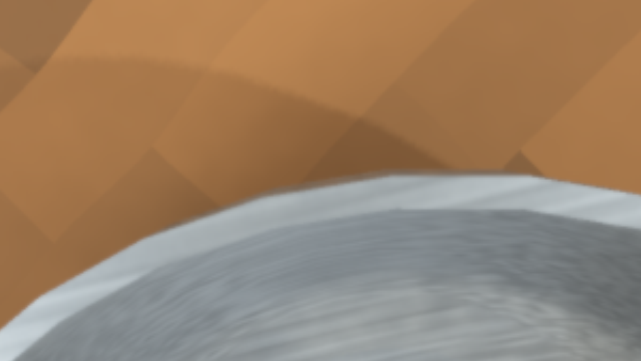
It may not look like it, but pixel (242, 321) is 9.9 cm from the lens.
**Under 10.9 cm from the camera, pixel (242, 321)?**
Yes.

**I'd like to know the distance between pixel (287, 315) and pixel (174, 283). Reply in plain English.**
The Euclidean distance from pixel (287, 315) to pixel (174, 283) measures 2.1 cm.

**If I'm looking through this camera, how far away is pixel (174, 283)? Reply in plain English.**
Pixel (174, 283) has a depth from the camera of 8.4 cm.

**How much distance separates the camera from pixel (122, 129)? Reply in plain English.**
The camera sees pixel (122, 129) at a depth of 9.9 cm.

